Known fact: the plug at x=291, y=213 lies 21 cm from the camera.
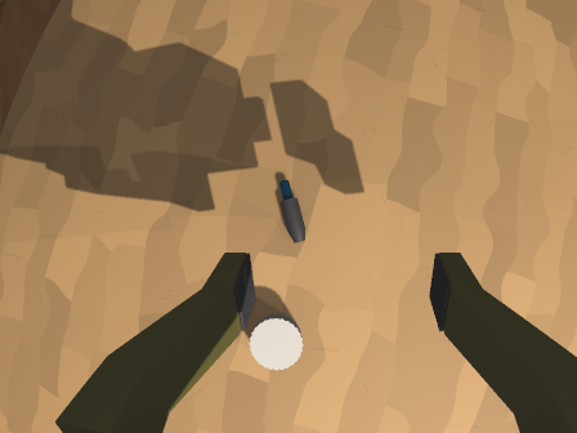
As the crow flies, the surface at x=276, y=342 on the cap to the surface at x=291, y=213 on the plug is 7 cm.
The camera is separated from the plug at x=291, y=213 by 21 cm.
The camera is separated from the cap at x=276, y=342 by 19 cm.
